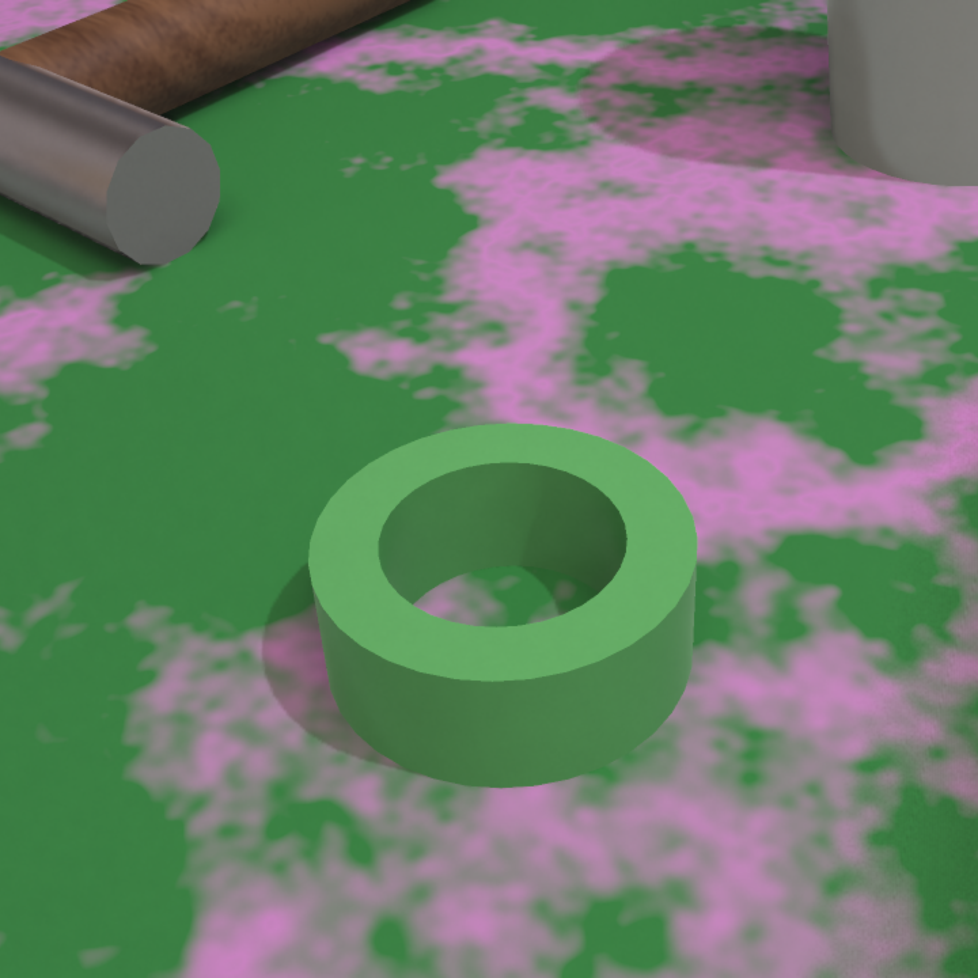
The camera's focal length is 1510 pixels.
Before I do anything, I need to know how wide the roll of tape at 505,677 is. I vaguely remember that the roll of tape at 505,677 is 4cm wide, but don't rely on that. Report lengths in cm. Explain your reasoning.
Distance ≈ 18.6 cm
Endpoints: (315, 605), (693, 605)
Size in the image = 693 − 315 = 378 px
Real size = distance × size in the image ÷ focal length = 18.6 × 378 ÷ 1510 = 4.7 cm
